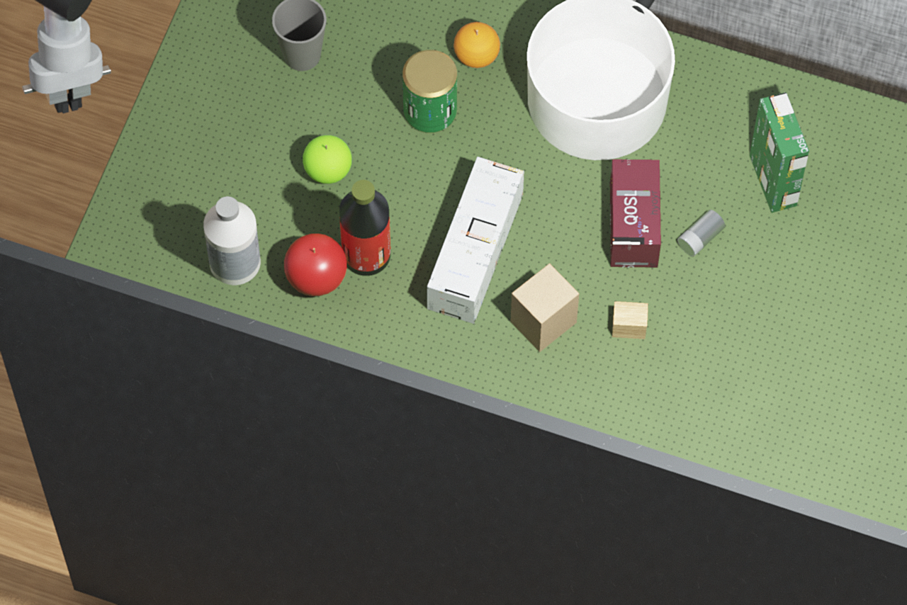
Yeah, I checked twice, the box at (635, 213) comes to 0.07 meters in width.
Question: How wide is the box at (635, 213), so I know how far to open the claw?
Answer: The stated value is 0.07 meters.

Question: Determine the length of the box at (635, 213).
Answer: 0.15 meters end to end.

